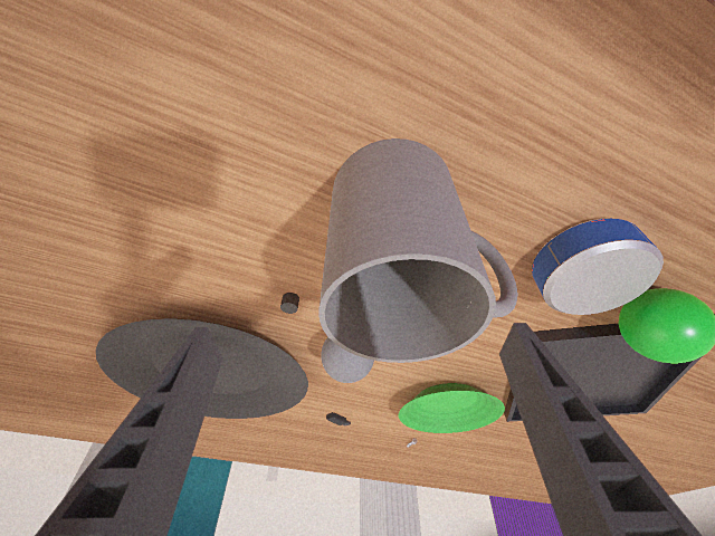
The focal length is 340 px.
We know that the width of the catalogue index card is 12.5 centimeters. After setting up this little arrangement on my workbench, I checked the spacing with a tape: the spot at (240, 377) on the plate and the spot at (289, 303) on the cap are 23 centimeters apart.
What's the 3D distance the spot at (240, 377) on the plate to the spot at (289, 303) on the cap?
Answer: 23 centimeters
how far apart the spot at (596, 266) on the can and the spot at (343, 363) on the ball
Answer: 27.5 centimeters
